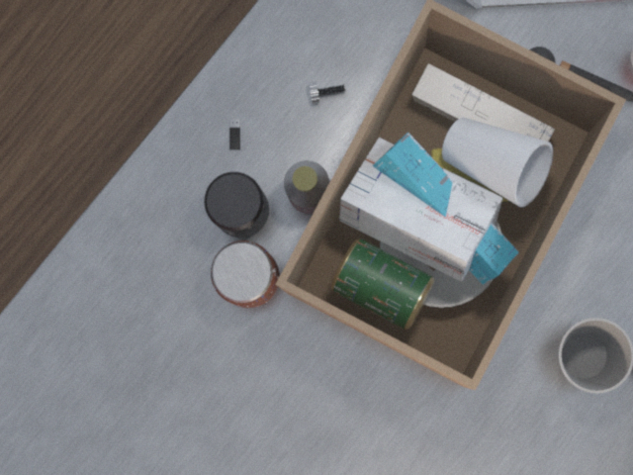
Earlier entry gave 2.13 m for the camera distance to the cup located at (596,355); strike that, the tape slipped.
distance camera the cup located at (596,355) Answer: It's 1.88 m away.
